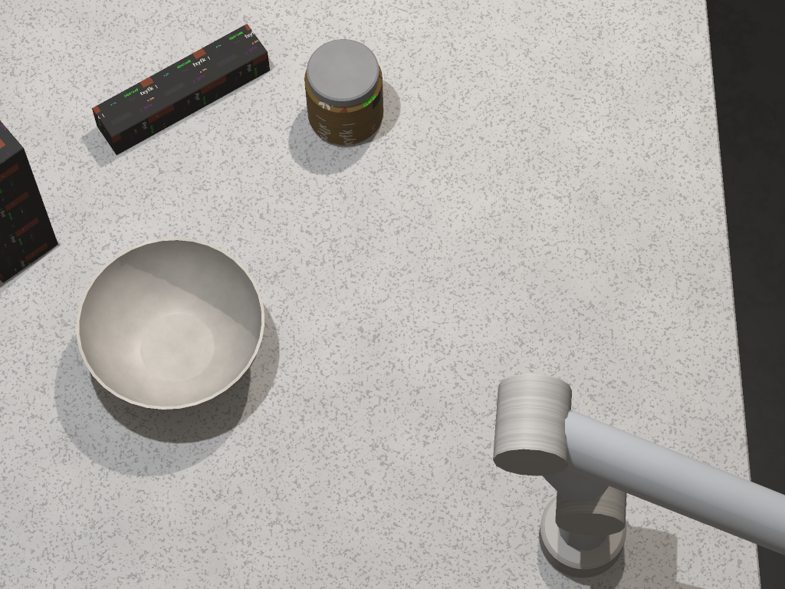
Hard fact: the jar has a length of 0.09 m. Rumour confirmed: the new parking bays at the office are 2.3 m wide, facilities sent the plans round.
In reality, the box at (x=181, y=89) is 0.04 m wide.
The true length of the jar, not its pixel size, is 0.09 m.
